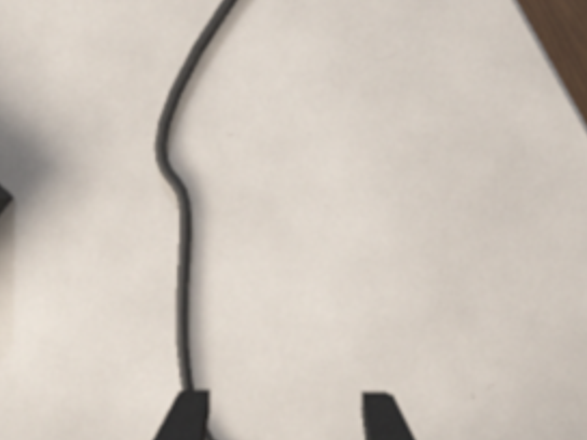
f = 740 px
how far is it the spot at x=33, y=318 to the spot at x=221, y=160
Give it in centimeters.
10.3
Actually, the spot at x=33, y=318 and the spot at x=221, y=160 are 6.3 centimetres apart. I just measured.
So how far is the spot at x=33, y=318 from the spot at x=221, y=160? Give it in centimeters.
6.3
